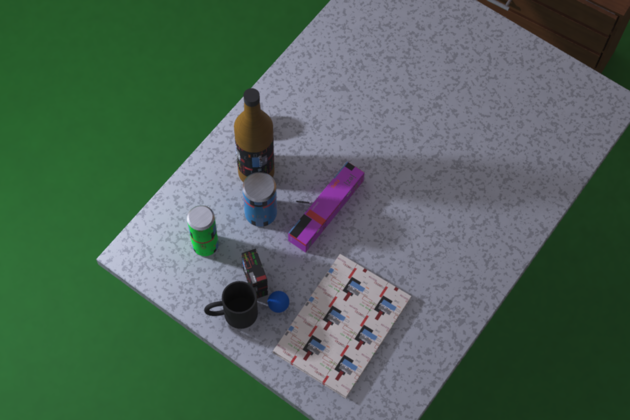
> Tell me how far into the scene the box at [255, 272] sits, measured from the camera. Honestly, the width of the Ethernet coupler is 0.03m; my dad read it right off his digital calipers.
2.11m
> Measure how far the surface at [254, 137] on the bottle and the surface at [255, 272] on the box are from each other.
0.26m
